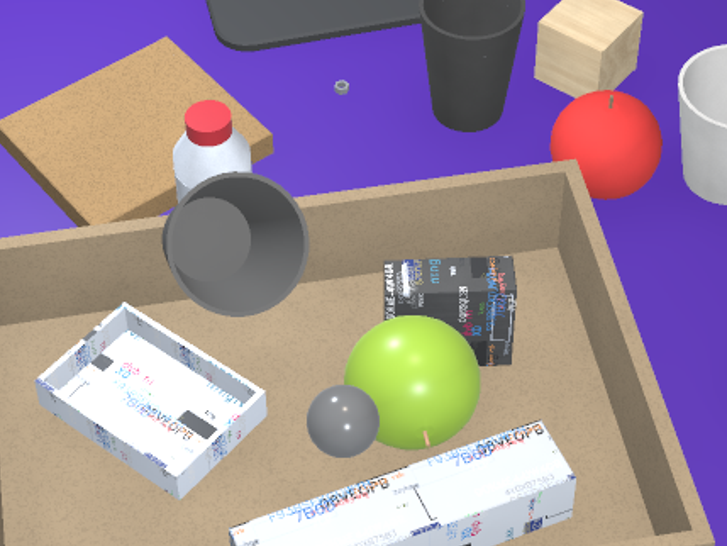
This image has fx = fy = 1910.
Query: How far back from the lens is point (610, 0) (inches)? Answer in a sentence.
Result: In camera coordinates, point (610, 0) has a depth of 54.1 inches.
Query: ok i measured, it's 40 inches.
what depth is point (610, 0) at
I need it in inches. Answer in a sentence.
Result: In camera coordinates, point (610, 0) has a depth of 40 inches.
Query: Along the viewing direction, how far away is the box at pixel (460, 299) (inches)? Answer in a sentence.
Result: The distance between the lens and the box at pixel (460, 299) is 33.9 inches.
